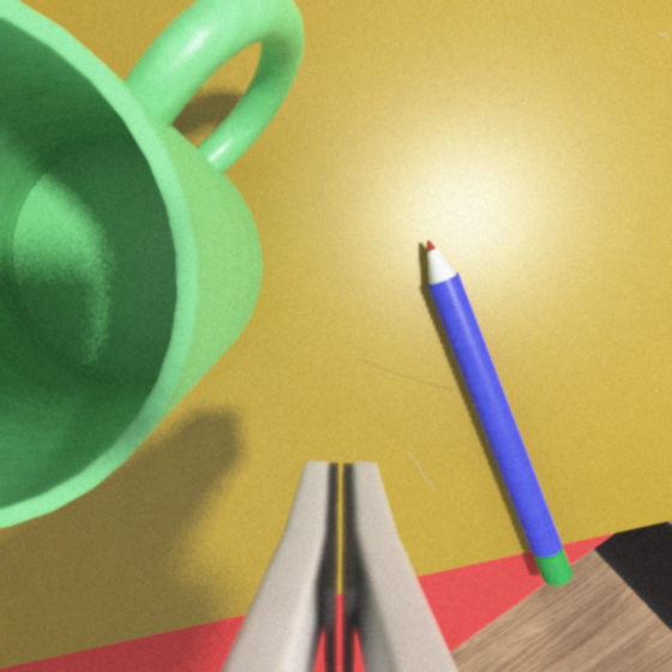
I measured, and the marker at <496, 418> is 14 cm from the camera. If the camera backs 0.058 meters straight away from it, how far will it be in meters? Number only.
0.198

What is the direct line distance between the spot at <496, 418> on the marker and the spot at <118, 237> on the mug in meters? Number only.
0.109

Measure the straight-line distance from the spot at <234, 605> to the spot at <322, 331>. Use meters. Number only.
0.085

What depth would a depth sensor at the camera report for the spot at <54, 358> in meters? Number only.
0.132

